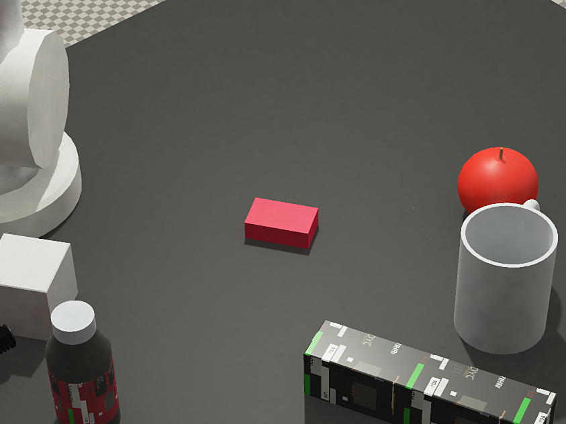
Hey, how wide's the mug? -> About 6.5 cm
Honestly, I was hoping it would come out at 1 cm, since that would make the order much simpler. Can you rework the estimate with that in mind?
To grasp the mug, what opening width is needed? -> About 6.5 cm
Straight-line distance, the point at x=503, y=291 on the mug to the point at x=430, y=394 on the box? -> About 9.9 cm
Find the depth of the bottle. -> About 107.6 cm
